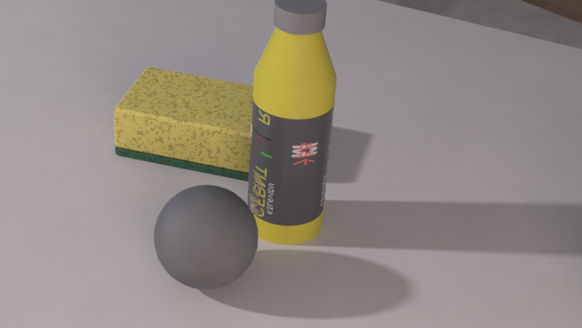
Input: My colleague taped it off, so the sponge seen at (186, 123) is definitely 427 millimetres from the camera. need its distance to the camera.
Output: 427 millimetres
